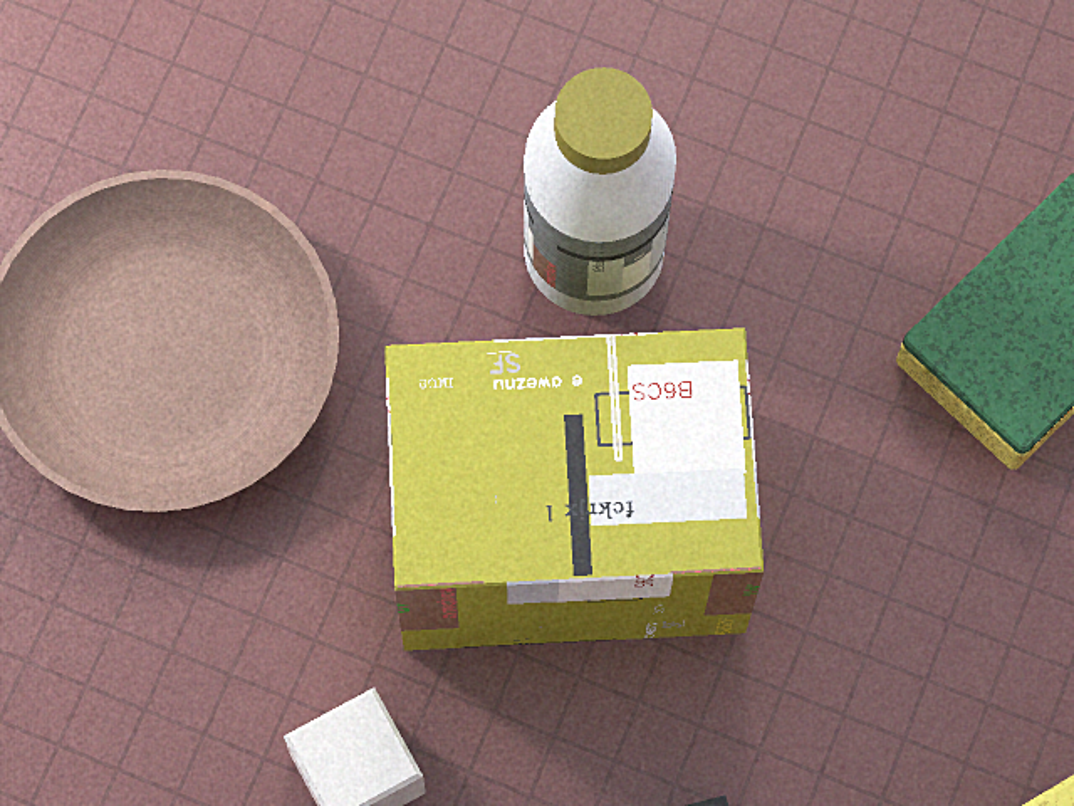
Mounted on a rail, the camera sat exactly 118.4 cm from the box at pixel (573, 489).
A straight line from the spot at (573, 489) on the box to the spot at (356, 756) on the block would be 13.5 cm long.
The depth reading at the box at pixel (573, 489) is 118.4 cm.
